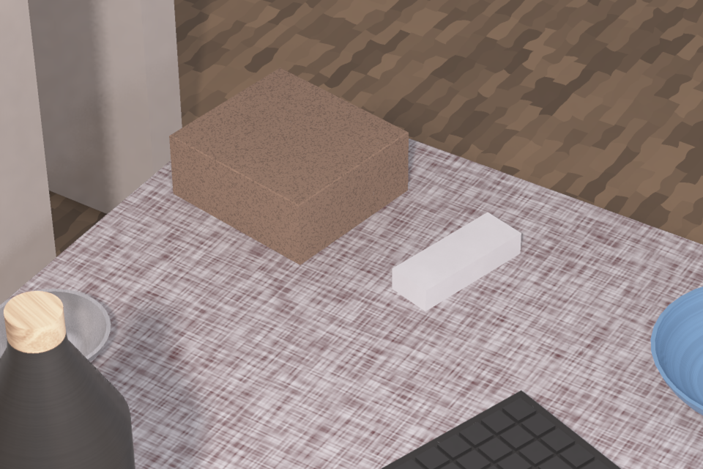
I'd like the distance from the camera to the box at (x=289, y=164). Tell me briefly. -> Roughly 5.5 ft from the viewpoint.
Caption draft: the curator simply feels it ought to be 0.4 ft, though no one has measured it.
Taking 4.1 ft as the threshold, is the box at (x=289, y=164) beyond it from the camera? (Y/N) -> Y.
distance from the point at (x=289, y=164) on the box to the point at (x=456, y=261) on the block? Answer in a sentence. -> That's roughly 0.5 ft.
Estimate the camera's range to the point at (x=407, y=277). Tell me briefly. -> Somewhere near 5.3 ft.
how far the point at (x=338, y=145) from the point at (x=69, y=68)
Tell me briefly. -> 3.6 ft or so.
